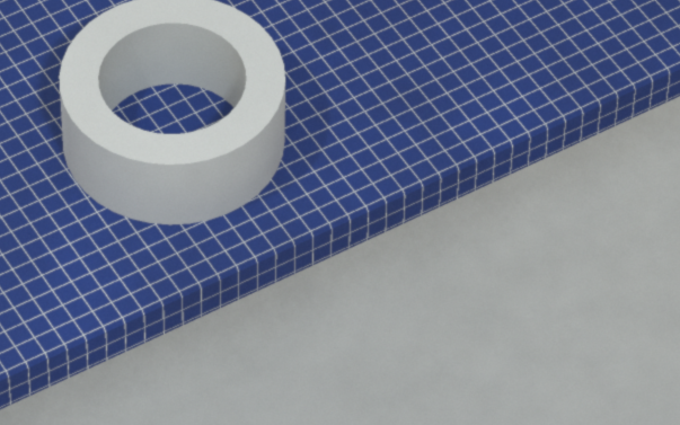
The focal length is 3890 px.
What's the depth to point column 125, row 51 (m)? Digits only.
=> 2.02
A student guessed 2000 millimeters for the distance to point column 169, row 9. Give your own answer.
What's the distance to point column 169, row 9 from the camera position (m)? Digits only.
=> 2.02
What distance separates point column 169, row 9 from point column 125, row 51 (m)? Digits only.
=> 0.03
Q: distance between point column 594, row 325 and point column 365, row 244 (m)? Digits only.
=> 0.19
